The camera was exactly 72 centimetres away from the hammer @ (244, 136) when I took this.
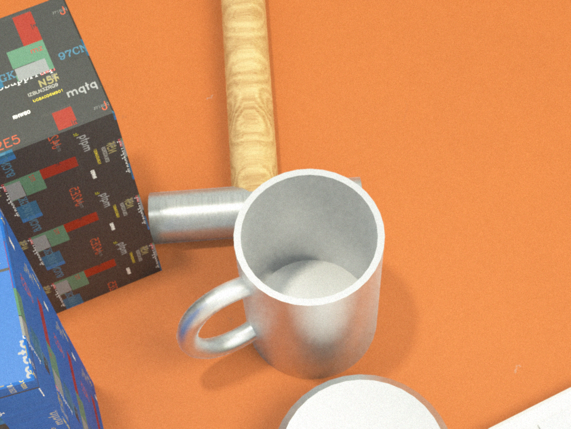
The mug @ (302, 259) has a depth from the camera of 70.8 centimetres.
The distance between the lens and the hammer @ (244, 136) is 72 centimetres.
